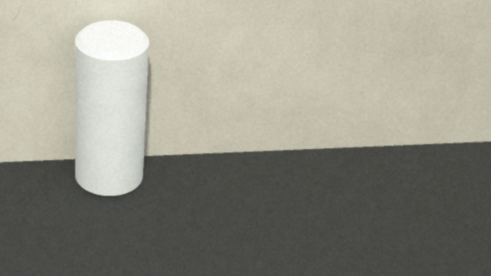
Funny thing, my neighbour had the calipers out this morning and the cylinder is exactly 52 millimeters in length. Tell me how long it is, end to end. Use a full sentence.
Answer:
The overall length of the cylinder works out to 52 millimeters.
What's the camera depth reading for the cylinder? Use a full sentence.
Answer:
The distance from the camera to the cylinder is 304 millimeters.
